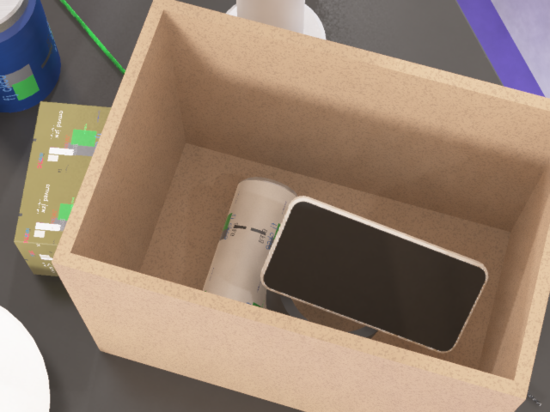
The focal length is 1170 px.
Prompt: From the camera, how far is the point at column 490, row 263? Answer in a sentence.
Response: Along the camera's viewing axis, the point at column 490, row 263 is 37.5 inches out.

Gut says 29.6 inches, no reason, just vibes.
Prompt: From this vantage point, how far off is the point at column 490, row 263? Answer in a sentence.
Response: The distance between the lens and the point at column 490, row 263 is 37.5 inches.

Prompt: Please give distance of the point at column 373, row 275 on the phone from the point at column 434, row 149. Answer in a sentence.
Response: The 3D distance between the point at column 373, row 275 on the phone and the point at column 434, row 149 comes to 4.2 inches.

